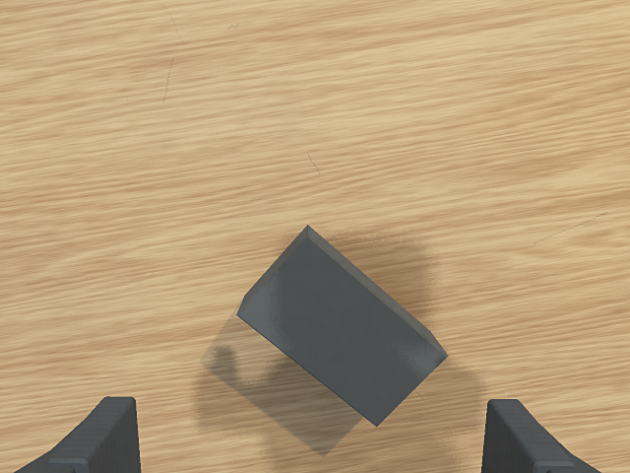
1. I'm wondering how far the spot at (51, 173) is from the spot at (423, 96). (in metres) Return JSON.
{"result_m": 0.147}
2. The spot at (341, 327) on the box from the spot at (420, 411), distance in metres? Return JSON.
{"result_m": 0.068}
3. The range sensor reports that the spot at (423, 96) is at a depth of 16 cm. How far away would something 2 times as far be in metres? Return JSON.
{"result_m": 0.32}
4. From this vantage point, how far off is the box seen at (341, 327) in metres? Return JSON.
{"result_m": 0.152}
